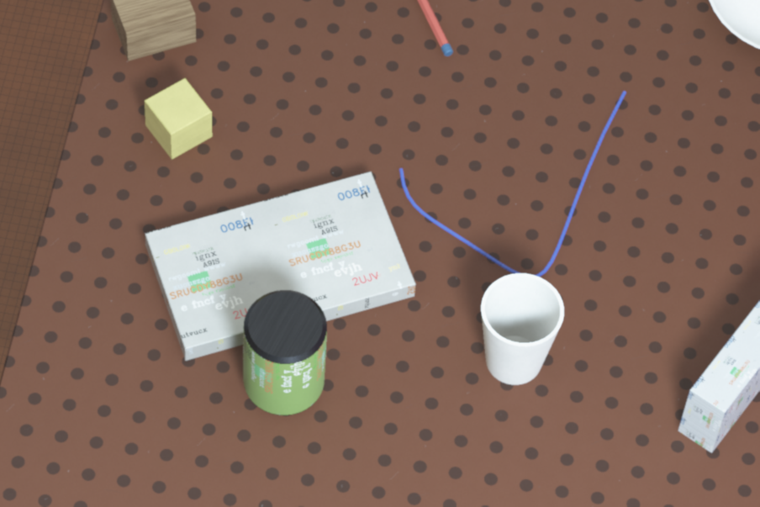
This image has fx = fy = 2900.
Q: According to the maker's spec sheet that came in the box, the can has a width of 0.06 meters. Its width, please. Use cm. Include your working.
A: True size = 6.0 cm (given)
So the width is 6.0 cm.
